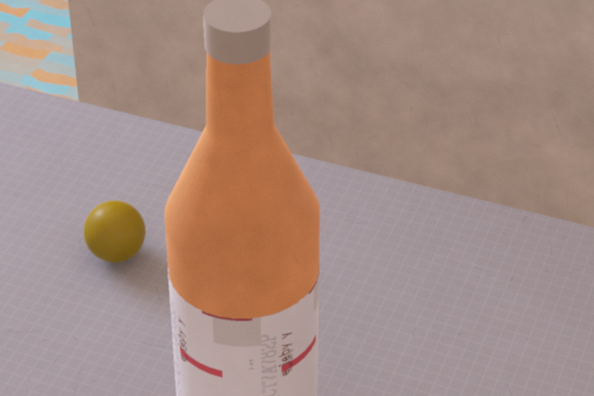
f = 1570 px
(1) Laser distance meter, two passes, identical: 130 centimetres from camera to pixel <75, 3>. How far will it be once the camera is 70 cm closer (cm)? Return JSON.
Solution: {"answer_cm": 60}
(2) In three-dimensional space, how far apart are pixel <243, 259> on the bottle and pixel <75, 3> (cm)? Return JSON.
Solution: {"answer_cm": 63.2}
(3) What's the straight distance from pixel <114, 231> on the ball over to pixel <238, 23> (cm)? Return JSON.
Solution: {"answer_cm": 32.1}
